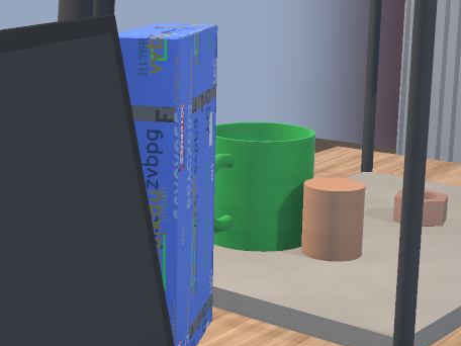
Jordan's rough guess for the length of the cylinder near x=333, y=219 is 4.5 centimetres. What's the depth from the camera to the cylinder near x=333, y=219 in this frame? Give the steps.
Real size ≈ 5.9 cm
Opposite edges: (331, 260), (334, 178)
Size in the image = √((334 - 331)² + (260 - 178)²) = 82 px
Focal length ≈ 990 px
Distance from the camera = focal length · real size / size in the image = 990 · 5.9 / 82 = 71.2 cm
